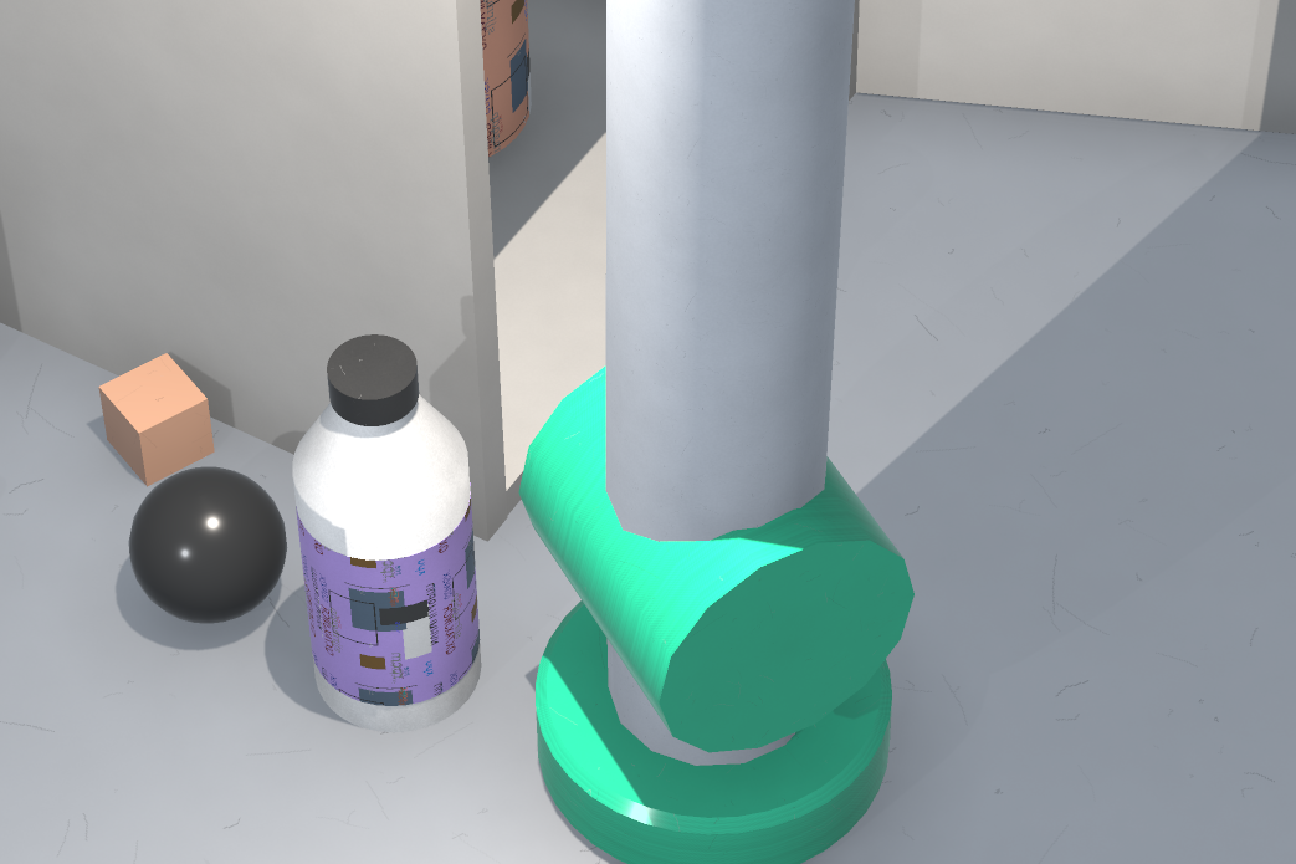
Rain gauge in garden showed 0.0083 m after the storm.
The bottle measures 0.06 m across.
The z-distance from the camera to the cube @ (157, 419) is 1.45 m.
